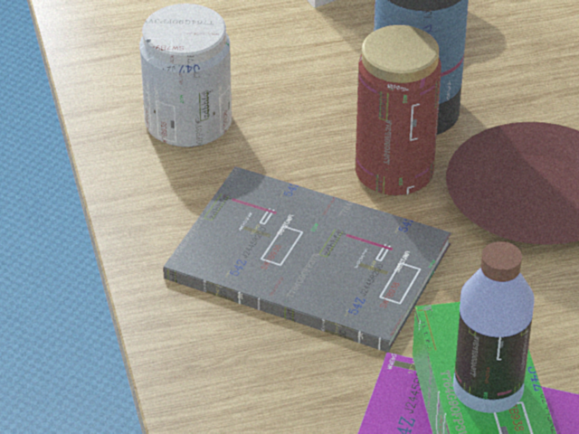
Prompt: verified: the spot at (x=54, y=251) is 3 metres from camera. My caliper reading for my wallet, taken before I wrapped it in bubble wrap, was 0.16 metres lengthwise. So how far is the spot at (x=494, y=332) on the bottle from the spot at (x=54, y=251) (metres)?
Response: 1.56

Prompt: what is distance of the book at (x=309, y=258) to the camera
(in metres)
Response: 1.83

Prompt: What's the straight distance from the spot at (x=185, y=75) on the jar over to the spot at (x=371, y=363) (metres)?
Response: 0.34

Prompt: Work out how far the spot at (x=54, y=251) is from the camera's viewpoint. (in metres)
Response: 3

